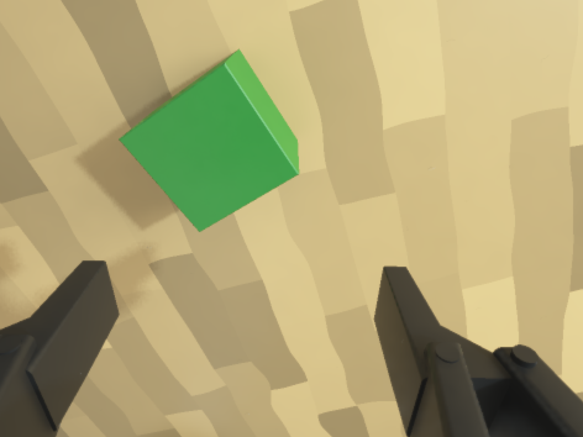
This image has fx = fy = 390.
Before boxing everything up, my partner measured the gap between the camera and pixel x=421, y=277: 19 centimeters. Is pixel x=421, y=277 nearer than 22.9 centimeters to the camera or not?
Yes.
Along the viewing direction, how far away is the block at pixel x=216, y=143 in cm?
12.1 centimeters.
